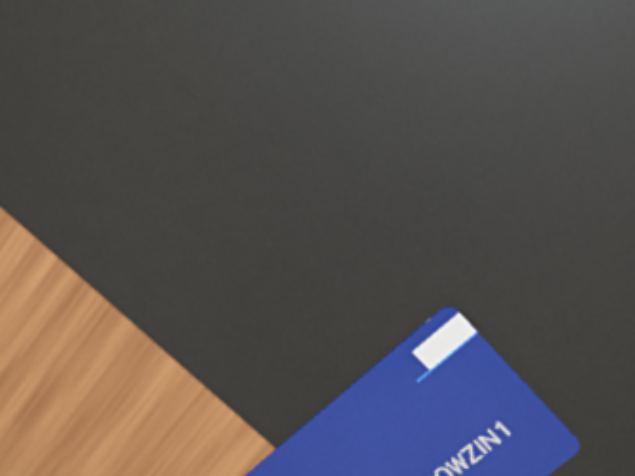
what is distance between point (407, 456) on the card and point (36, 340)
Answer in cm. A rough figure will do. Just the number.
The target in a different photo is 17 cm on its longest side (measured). 10
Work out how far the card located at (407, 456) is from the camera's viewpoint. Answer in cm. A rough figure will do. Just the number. 17
